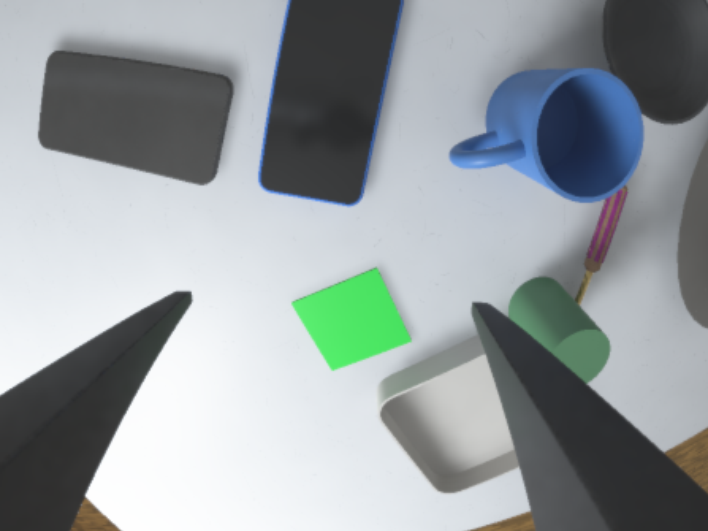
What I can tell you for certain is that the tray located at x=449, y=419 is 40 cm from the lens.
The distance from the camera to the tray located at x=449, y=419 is 40 cm.
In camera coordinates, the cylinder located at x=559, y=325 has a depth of 27.5 cm.
